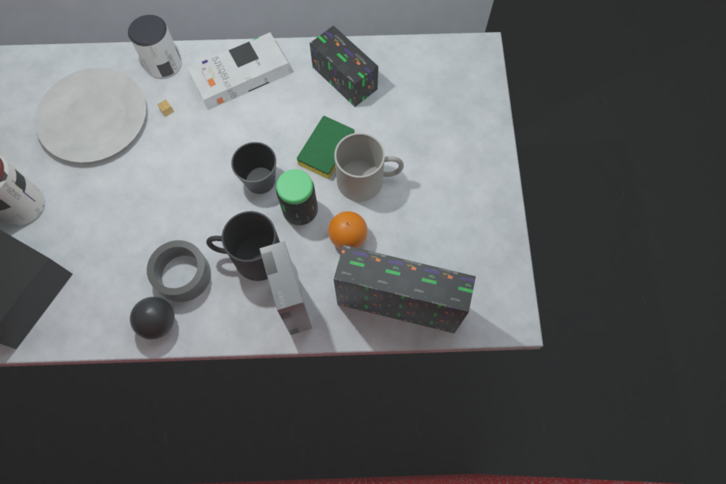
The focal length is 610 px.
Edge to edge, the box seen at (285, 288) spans 4 centimetres.
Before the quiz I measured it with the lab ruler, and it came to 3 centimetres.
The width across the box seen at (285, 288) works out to 3 centimetres.
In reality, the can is 5 centimetres wide.
